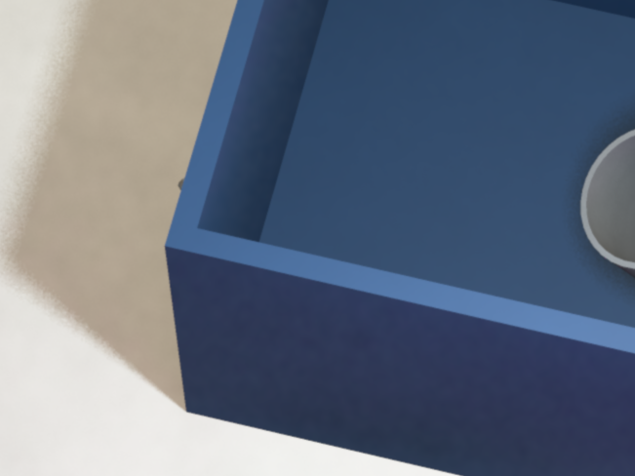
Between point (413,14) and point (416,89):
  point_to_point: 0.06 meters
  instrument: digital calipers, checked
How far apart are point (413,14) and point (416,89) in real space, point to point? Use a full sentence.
The Euclidean distance from point (413,14) to point (416,89) measures 0.06 meters.
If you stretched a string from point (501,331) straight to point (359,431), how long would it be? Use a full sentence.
Point (501,331) and point (359,431) are 0.25 meters apart.
